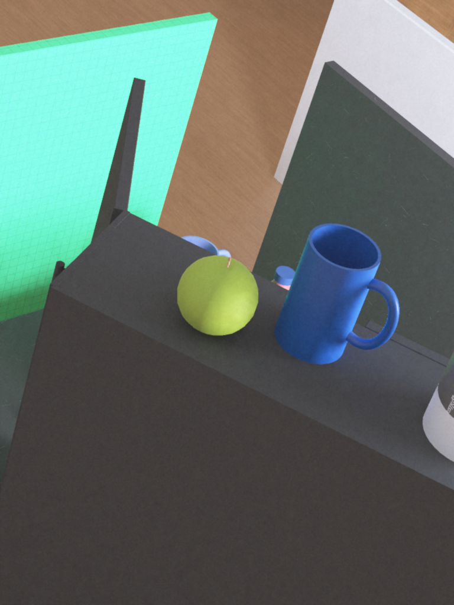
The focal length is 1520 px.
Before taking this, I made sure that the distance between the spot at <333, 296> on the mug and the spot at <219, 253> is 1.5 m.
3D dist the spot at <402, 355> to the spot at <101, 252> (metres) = 0.4
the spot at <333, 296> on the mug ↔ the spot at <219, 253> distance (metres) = 1.5
